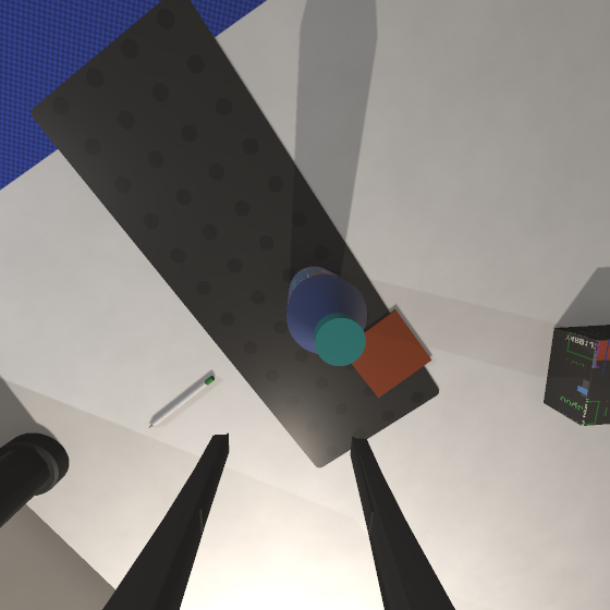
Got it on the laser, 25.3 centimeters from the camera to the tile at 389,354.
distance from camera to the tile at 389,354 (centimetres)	25.3
